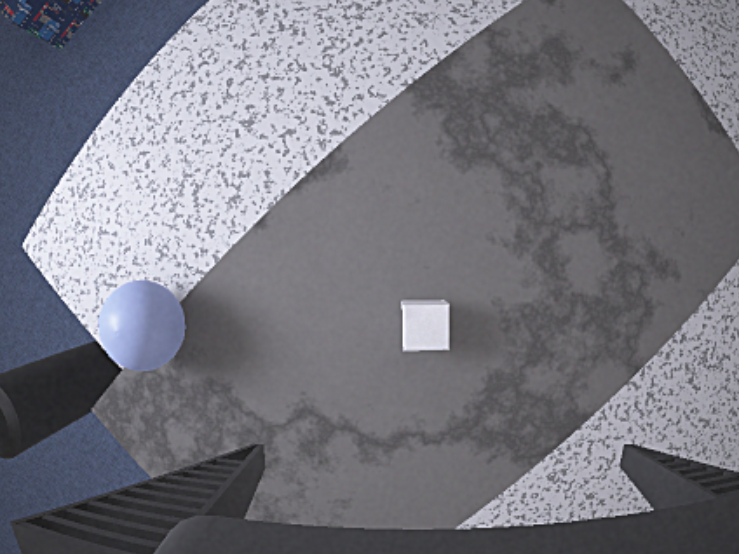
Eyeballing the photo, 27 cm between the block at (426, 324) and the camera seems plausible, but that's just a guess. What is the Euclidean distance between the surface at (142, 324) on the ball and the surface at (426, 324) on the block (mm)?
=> I get 197 mm.
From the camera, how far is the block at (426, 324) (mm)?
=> Approximately 305 mm.
